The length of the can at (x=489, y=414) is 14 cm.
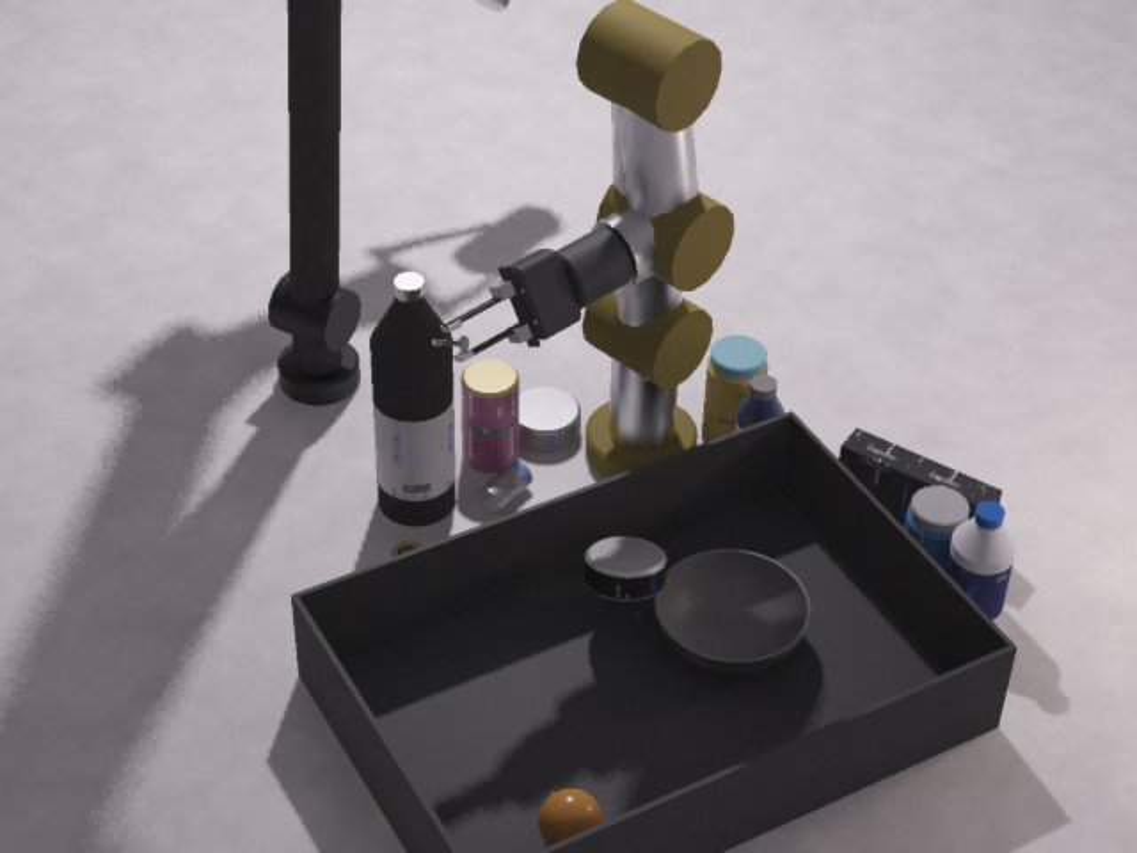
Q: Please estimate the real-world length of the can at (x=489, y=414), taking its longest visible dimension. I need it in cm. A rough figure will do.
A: 14 cm
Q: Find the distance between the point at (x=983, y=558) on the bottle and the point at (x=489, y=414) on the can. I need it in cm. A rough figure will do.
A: Around 60 cm
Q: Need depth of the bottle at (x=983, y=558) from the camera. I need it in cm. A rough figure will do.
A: Around 233 cm
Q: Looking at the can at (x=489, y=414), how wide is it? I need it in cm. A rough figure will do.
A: Around 6 cm
